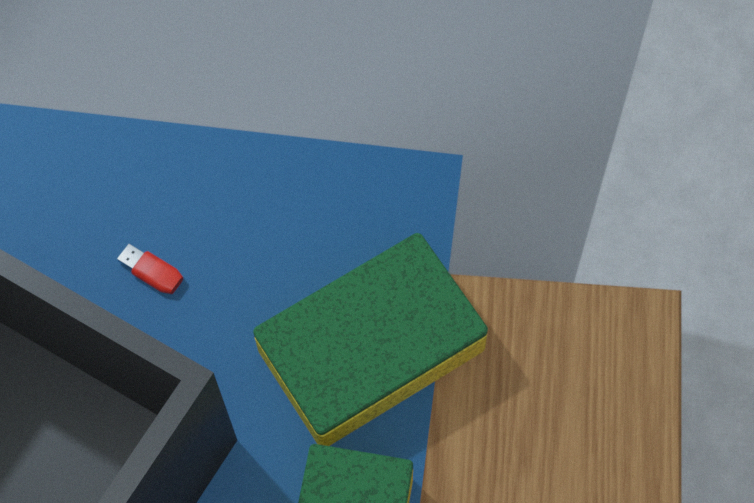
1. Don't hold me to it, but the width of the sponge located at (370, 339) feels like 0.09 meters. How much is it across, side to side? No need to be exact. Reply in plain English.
I'd say 0.08 meters.
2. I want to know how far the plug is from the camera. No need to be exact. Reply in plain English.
It's 0.89 meters away.
